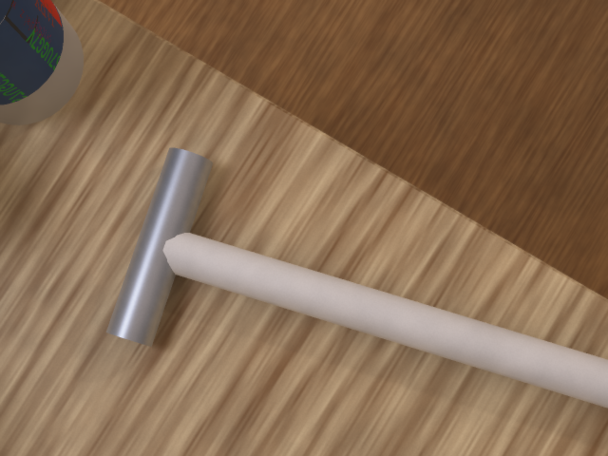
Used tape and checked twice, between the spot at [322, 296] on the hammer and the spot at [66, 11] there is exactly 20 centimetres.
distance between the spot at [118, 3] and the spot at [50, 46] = 76.6 centimetres
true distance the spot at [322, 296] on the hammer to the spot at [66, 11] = 20 centimetres
